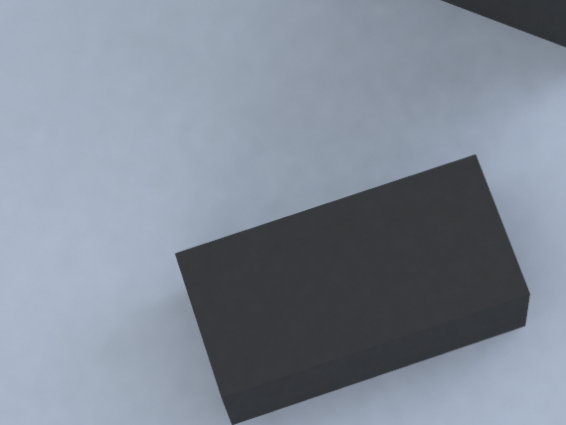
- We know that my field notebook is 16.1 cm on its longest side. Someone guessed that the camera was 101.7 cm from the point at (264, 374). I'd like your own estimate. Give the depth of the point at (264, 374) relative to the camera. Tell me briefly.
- The camera is 47.3 cm from the point at (264, 374).
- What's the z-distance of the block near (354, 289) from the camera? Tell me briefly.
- Around 47.9 cm.
